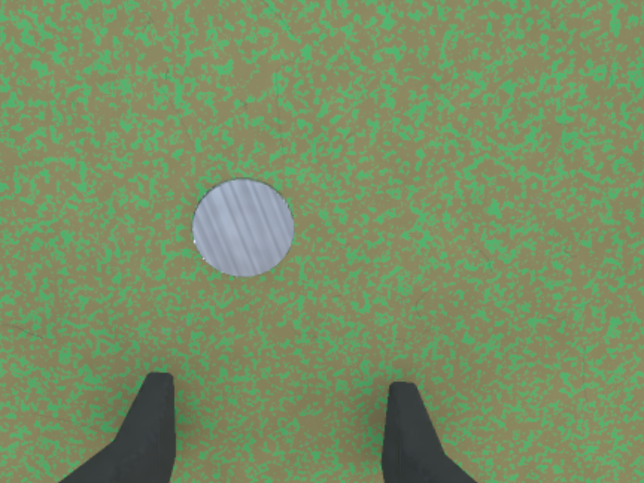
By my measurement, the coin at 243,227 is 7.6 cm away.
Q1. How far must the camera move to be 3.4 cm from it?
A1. 4.2 cm.

